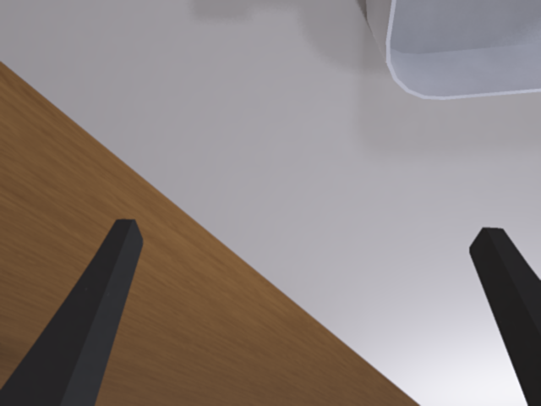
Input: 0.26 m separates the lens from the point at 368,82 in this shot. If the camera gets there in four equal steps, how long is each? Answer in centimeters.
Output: 6.5 centimetres.
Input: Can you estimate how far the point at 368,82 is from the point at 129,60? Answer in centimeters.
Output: 16.2 centimetres.
